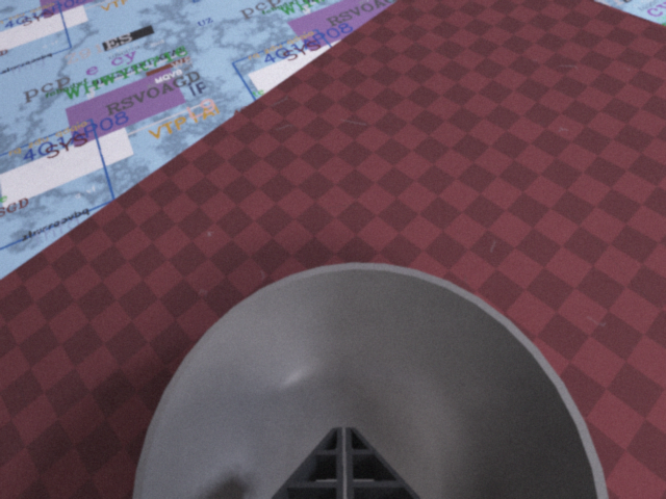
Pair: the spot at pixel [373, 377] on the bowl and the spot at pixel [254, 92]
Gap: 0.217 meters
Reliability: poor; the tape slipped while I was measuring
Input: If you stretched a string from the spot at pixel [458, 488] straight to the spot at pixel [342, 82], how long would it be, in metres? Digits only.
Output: 0.245
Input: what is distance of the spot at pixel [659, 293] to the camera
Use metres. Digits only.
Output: 0.185
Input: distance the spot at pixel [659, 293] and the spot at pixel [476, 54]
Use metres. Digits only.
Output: 0.19
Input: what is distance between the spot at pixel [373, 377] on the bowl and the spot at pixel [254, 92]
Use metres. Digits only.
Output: 0.212
